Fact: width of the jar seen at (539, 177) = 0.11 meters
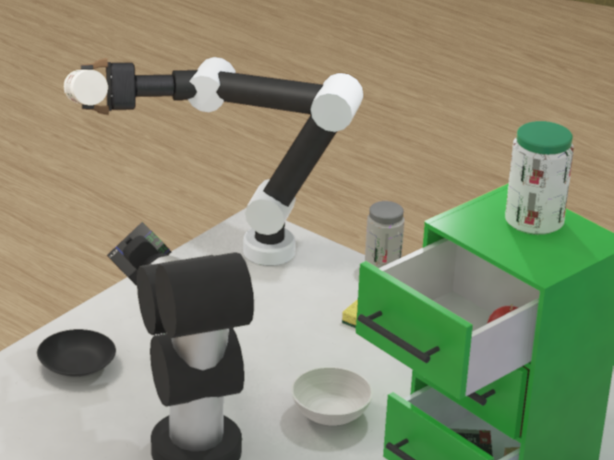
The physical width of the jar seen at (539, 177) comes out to 0.11 meters.
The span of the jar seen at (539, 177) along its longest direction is 0.21 meters.
